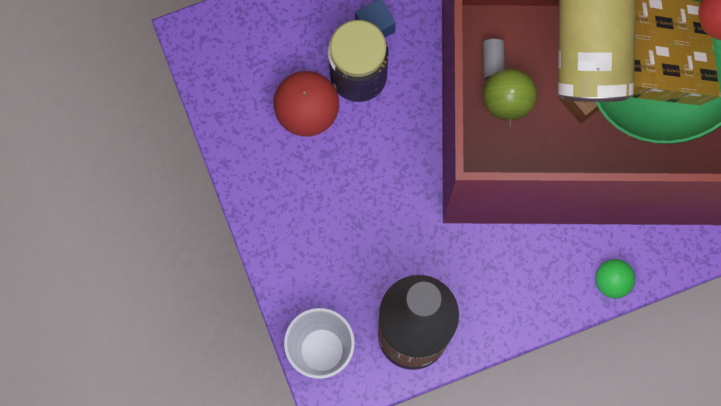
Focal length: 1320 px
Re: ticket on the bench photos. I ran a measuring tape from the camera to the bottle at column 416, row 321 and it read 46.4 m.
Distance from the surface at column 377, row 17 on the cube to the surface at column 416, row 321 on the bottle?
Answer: 16.9 inches.
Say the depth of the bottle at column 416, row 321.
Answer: It looks closer to 46.4 inches, so I'd double-check that 46.4 m.
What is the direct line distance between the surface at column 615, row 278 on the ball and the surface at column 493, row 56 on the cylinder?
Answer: 11 inches.
